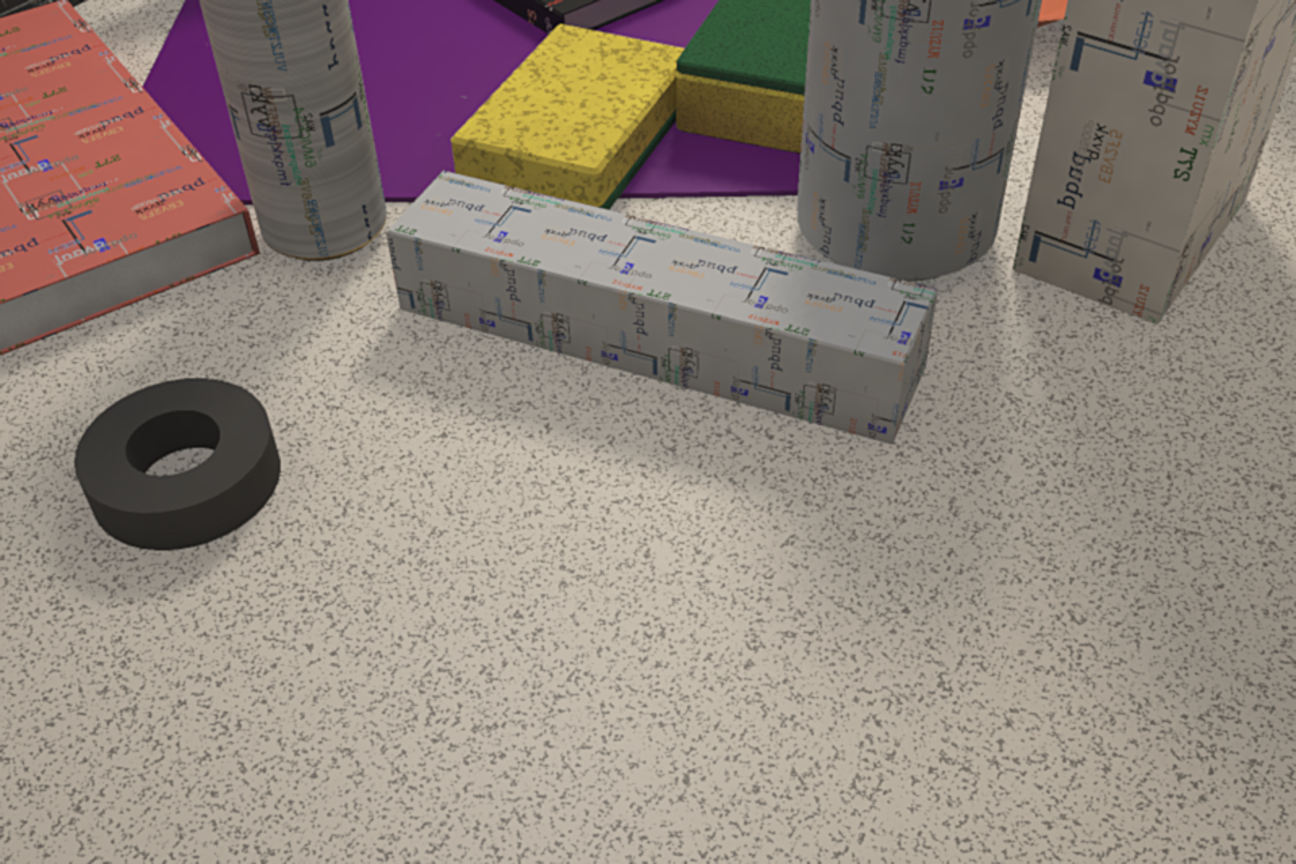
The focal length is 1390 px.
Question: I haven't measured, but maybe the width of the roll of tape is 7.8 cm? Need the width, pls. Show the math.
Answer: Depth ≈ 47.2 cm
Endpoints: (85, 495), (272, 433)
Apparent size = √((272 - 85)² + (495 - 433)²) = 197 px
True size = depth × apparent size / focal length = 47.2 × 197 / 1390 = 6.7 cm
